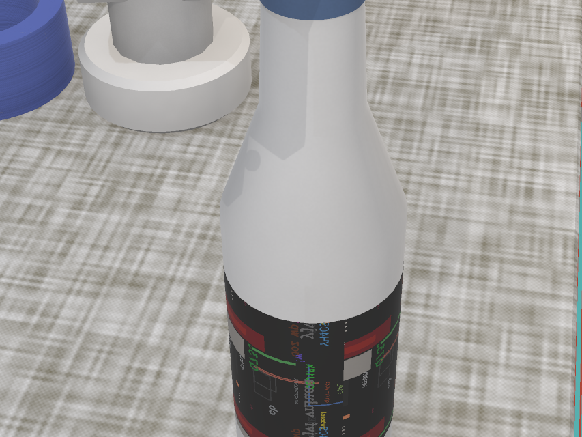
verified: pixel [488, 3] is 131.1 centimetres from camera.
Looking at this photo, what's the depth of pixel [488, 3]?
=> 131.1 centimetres
